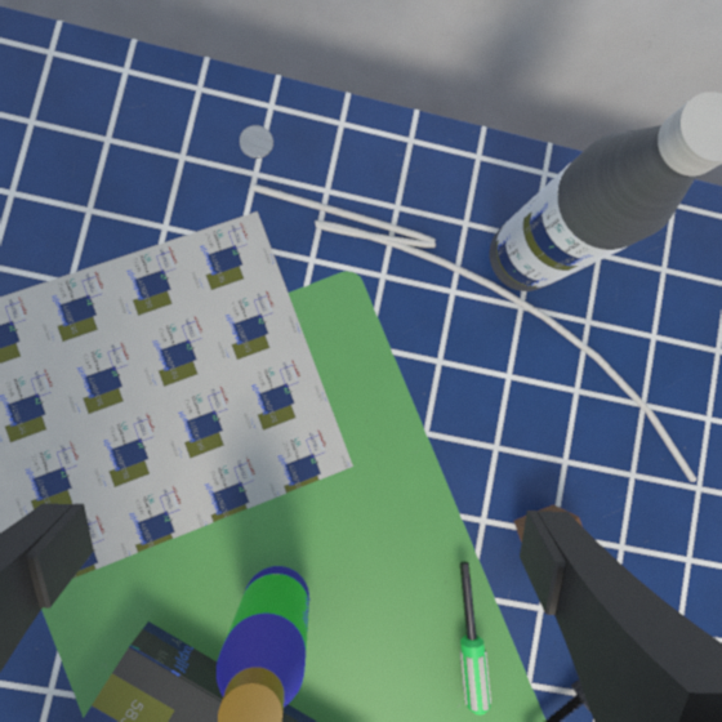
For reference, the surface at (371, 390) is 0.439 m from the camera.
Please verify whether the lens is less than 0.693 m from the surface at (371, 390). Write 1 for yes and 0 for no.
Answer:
1
